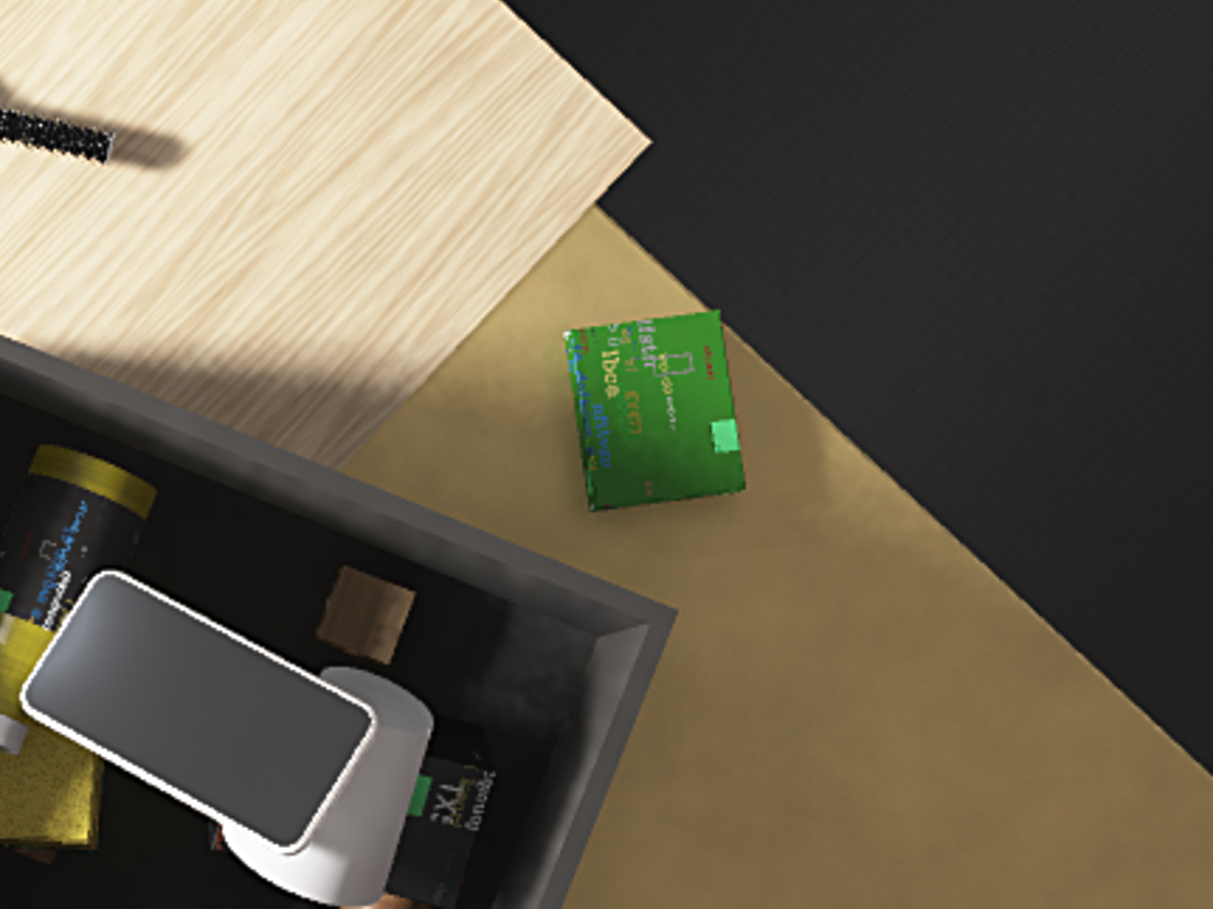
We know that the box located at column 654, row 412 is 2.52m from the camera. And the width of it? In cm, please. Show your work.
Distance ≈ 252.0 cm (as stated)
Edge pixels: (579, 422), (732, 399)
Size in the image = √((732 − 579)² + (422 − 399)²) = 155 px
Focal length ≈ 5150 px
True size = distance × size in the image / focal length = 252.0 × 155 / 5150 = 7.6 cm
